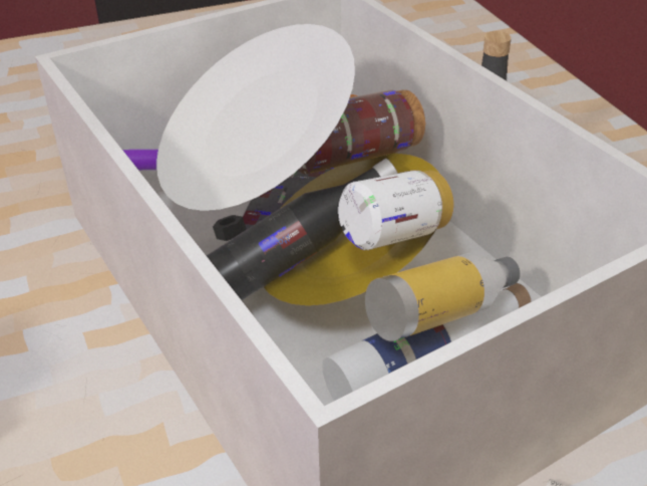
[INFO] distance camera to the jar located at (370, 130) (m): 0.91
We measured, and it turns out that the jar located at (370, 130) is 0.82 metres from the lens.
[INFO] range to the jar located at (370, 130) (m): 0.82
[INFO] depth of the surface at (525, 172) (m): 0.8
